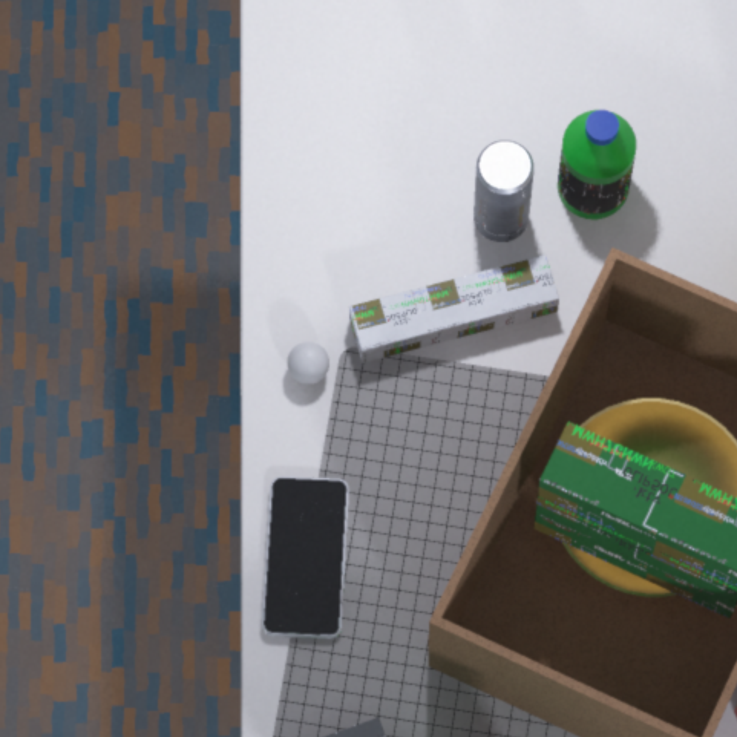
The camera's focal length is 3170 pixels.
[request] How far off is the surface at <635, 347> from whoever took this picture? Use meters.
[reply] About 2.97 m
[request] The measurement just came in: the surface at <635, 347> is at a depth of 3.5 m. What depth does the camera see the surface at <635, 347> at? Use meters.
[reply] 3.5 m
